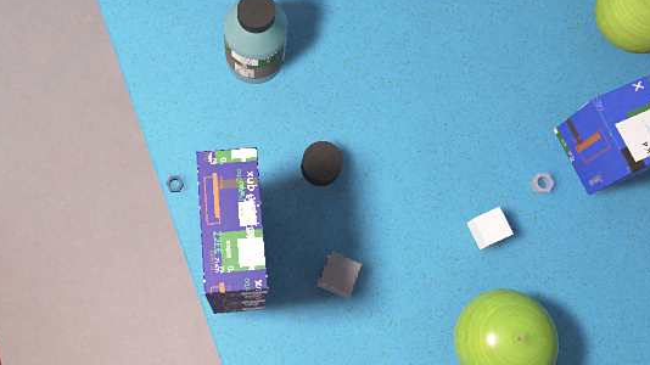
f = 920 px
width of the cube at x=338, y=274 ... 27 mm
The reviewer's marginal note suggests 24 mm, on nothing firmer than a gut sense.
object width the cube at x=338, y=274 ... 27 mm
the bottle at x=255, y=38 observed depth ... 726 mm
